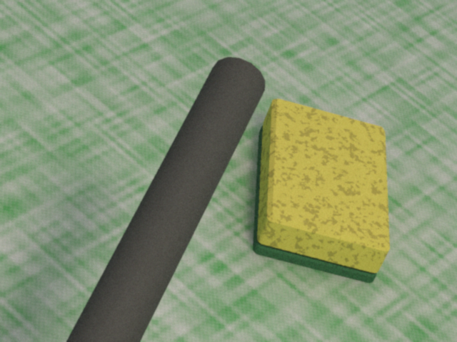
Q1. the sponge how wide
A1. 0.067 m

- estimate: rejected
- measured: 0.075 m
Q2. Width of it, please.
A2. 0.075 m

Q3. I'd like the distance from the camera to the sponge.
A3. 0.875 m

